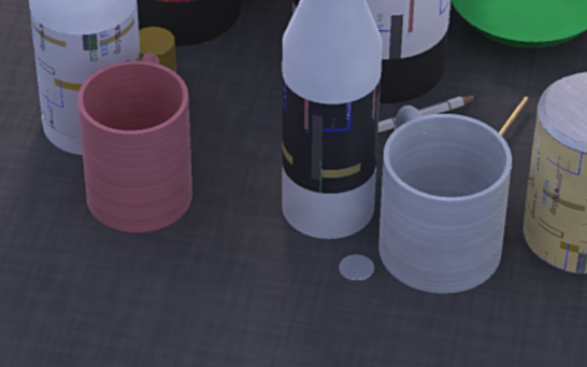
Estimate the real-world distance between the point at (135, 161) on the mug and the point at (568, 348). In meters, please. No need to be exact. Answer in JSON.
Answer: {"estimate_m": 0.29}
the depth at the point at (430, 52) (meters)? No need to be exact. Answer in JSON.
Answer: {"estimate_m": 1.34}
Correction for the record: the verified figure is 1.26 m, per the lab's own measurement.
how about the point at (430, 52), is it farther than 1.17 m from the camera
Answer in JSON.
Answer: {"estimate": true}
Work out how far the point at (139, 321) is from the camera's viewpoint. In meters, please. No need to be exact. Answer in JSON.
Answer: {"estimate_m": 1.14}
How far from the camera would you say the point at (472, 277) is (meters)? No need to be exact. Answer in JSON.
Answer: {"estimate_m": 1.15}
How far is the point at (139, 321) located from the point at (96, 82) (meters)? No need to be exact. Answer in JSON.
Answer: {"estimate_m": 0.15}
